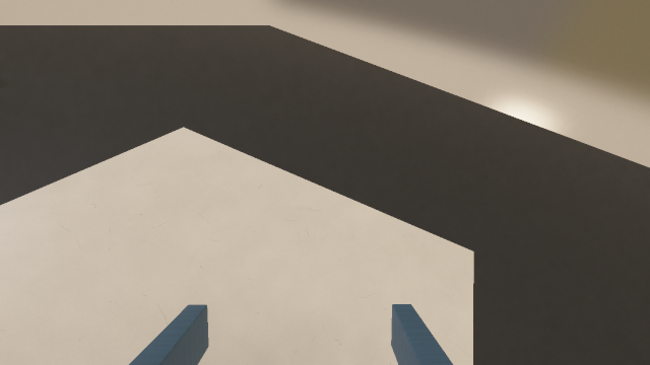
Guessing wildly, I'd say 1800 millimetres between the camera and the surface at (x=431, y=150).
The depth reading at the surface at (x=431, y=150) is 2459 millimetres.
